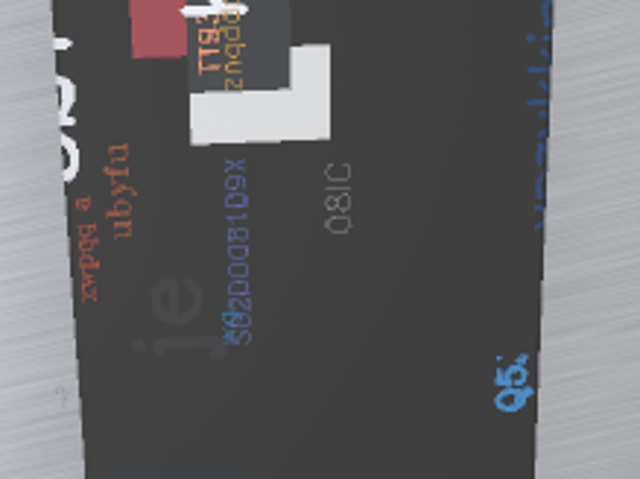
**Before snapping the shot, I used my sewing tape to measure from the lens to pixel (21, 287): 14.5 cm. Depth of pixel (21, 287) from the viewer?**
14.5 cm

